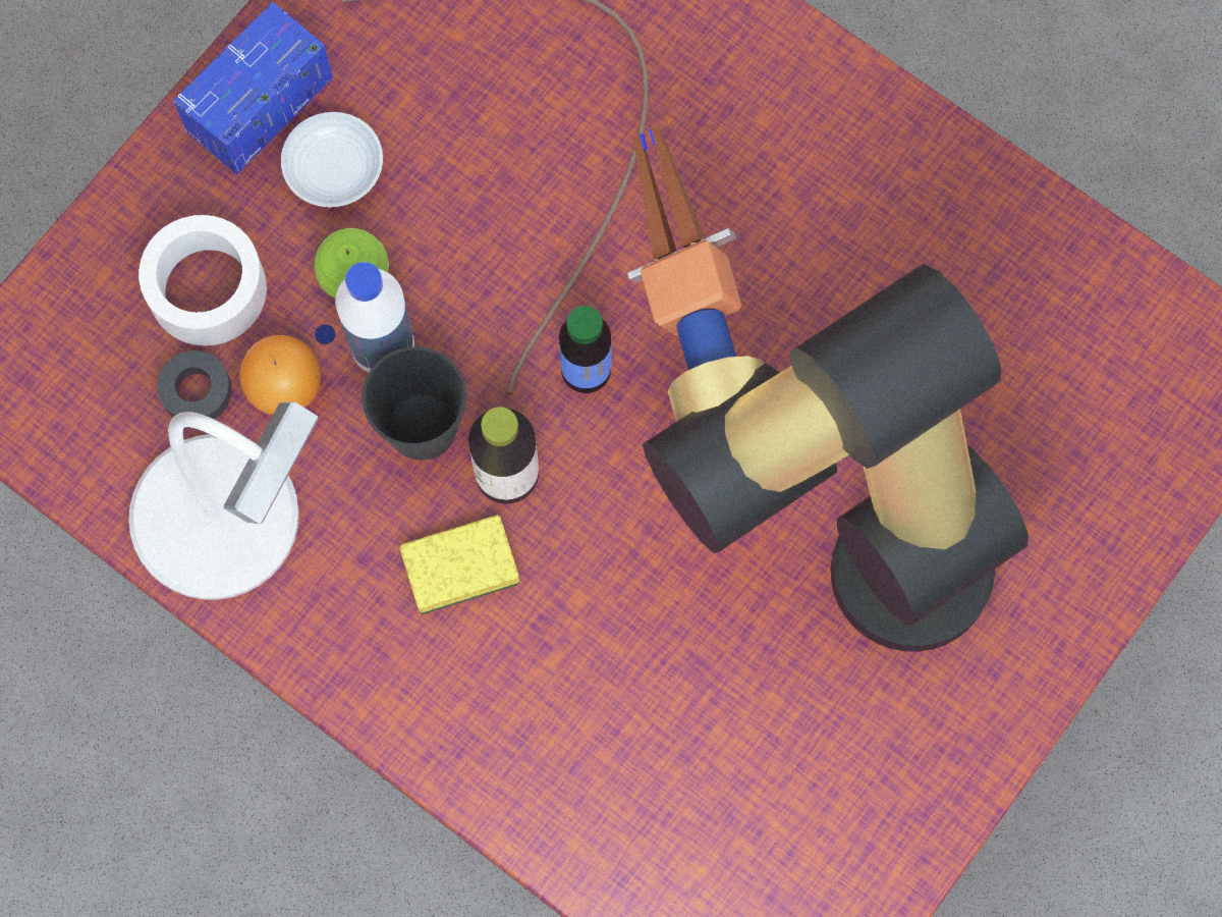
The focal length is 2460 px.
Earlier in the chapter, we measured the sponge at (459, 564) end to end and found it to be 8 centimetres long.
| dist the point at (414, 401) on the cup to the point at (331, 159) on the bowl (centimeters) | 22 |
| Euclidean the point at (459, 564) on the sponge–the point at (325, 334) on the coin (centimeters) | 22 |
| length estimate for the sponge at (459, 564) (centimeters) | 8 |
